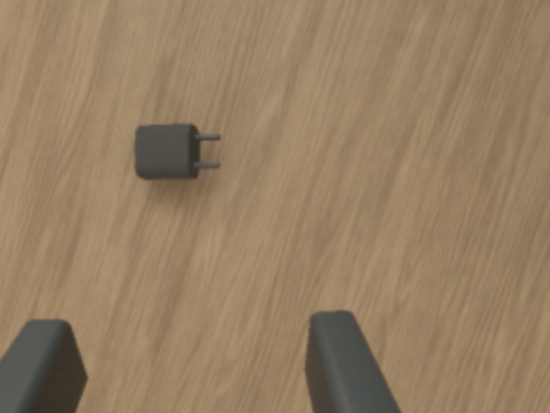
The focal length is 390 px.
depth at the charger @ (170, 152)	259 mm
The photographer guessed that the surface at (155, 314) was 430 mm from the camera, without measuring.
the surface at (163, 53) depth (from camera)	292 mm
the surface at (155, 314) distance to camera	277 mm
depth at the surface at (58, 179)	297 mm
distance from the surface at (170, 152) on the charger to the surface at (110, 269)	103 mm
